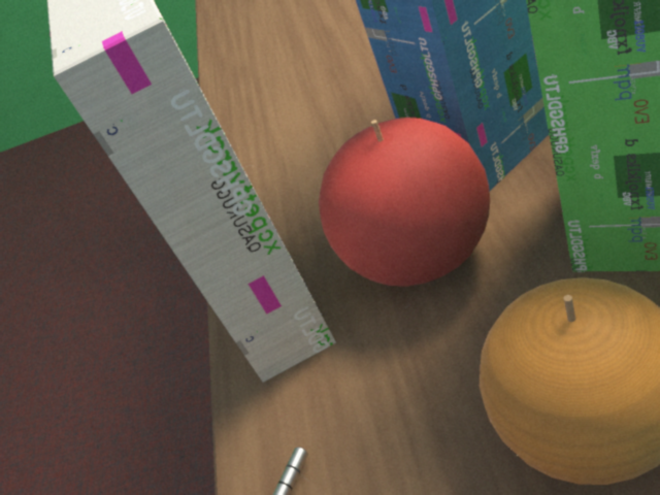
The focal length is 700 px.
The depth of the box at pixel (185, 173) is 26.2 centimetres.
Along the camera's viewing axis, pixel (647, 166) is 26.8 centimetres out.
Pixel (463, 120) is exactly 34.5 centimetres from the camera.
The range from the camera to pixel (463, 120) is 34.5 centimetres.
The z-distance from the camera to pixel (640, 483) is 24.4 centimetres.
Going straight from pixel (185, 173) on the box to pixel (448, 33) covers 13.9 centimetres.
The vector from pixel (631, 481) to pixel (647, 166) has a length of 11.6 centimetres.
